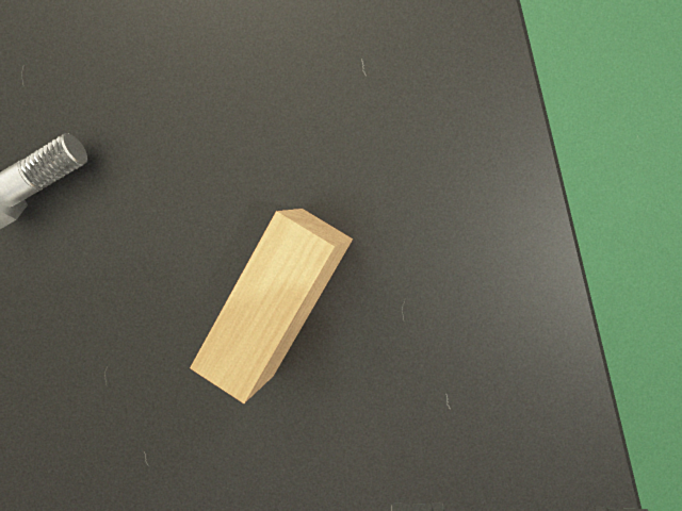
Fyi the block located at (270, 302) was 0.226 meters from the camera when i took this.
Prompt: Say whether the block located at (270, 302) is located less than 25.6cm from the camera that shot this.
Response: Yes

